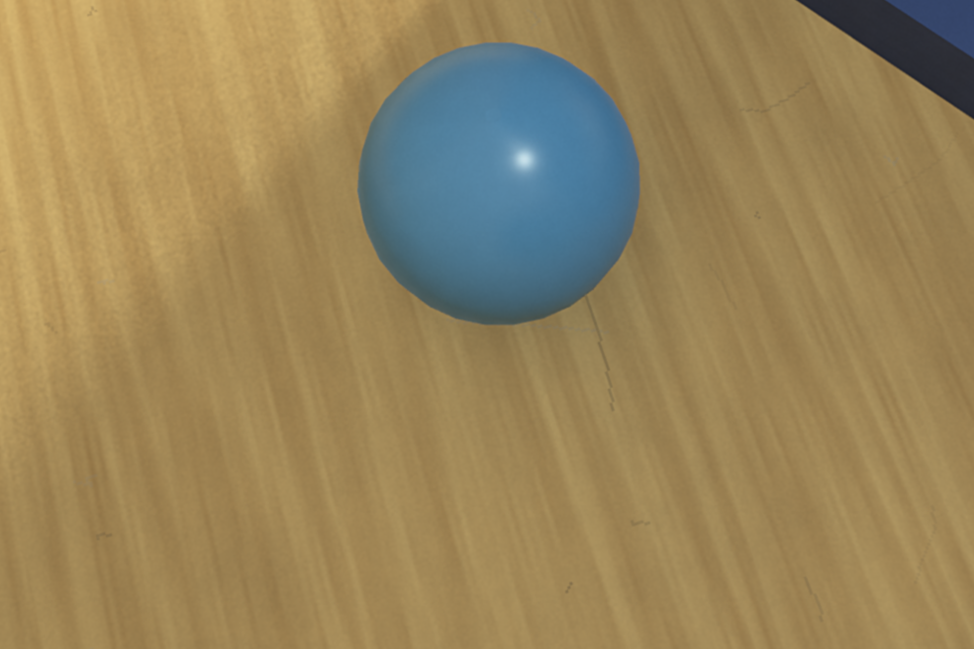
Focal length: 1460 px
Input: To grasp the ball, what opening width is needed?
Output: 0.041 metres
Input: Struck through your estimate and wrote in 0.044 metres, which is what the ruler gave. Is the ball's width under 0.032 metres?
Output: No
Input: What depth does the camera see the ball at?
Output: 0.216 metres
